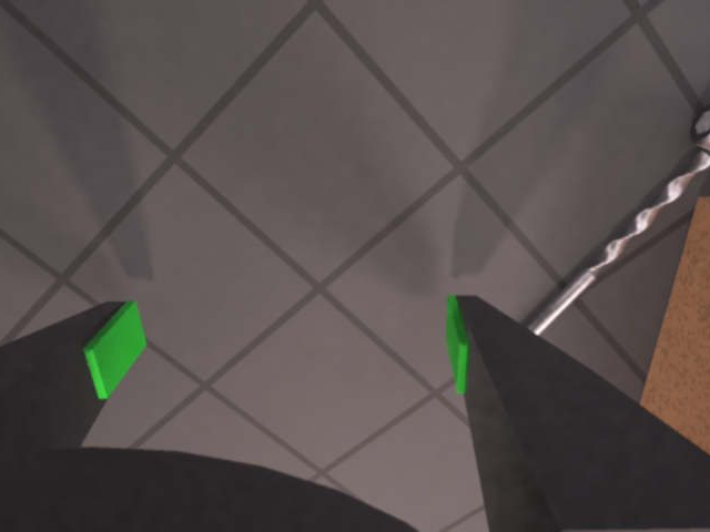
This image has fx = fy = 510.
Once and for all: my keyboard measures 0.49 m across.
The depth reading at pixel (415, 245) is 0.121 m.
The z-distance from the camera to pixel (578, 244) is 0.119 m.
